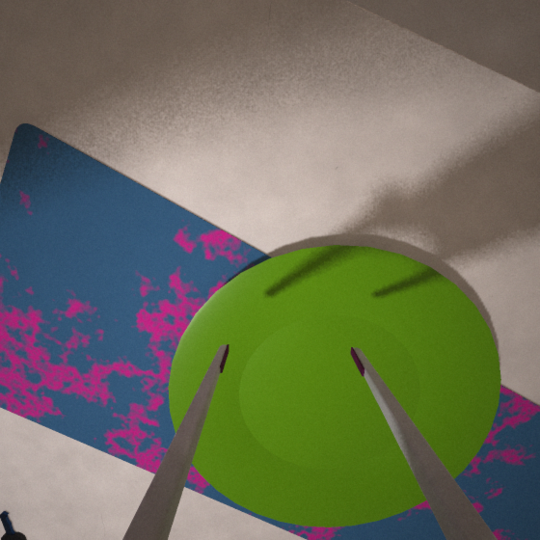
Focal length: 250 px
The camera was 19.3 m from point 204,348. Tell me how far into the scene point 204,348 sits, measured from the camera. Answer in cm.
That 19.3 m doesn't fit this picture. I'd estimate 19.3 cm.
